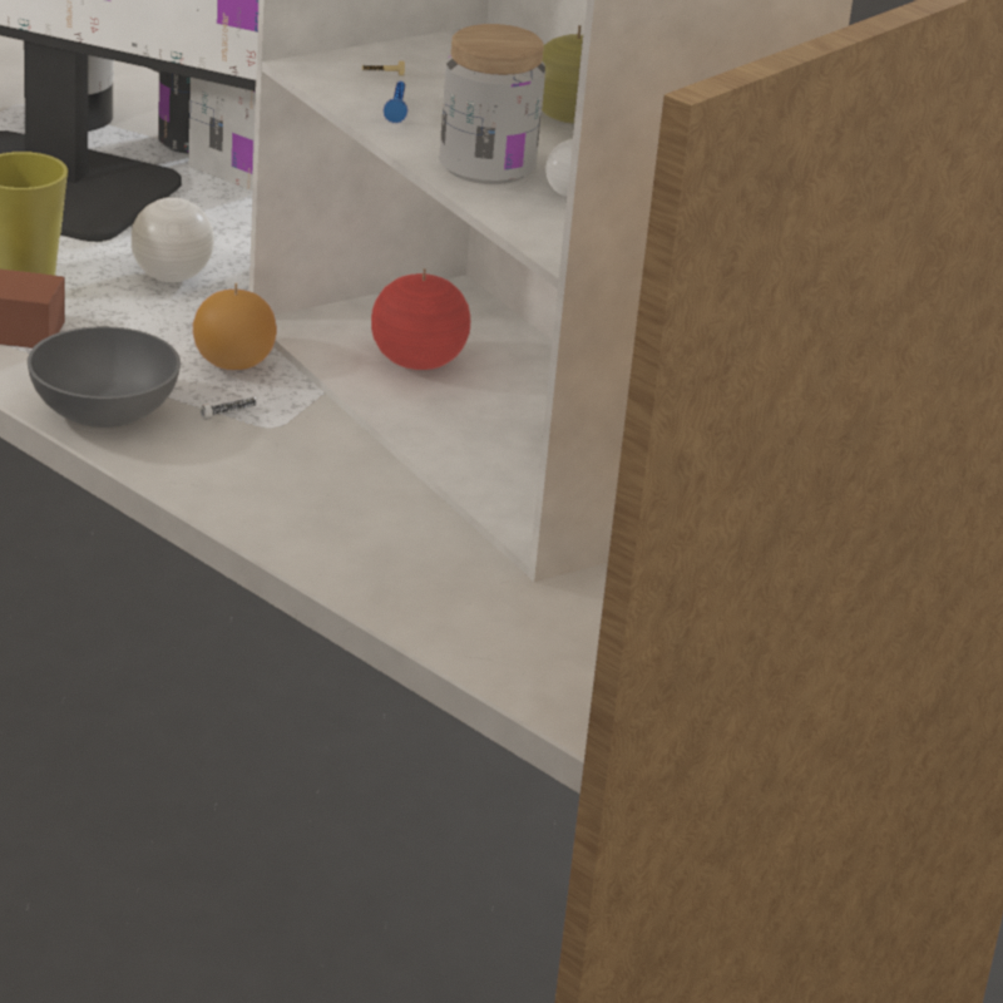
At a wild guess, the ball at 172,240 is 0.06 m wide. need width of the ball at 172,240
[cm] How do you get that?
Depth ≈ 230.6 cm
Edge pixels: (131, 240), (213, 240)
Apparent size = 213 - 131 = 82 px
Focal length ≈ 2640 px
Real size = depth × apparent size / focal length = 230.6 × 82 / 2640 = 7.2 cm
